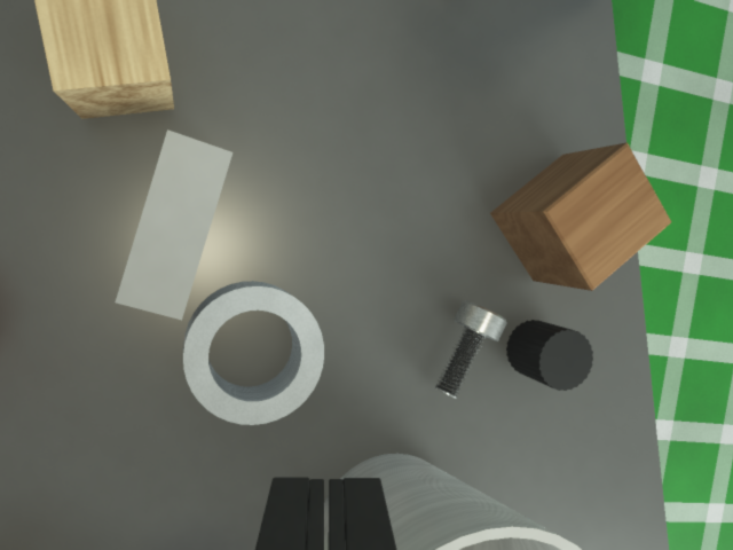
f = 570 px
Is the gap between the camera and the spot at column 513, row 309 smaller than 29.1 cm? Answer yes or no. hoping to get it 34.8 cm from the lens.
yes
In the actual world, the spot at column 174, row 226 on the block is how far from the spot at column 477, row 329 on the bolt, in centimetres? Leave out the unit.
11.7
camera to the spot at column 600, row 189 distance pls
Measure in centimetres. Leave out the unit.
20.8
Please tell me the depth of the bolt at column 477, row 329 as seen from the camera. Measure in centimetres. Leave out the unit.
22.1
